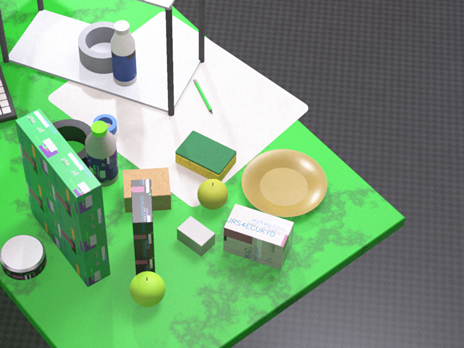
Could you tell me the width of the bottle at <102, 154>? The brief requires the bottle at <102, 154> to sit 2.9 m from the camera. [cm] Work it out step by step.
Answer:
Distance ≈ 234.6 cm
Opposite edges: (86, 155), (116, 152)
Apparent size = sqrt((116 - 86)^2 + (155 - 152)^2) = 30 px
Focal length ≈ 1220 px
Actual size = distance * apparent size / focal length = 234.6 * 30 / 1220 = 5.8 cm
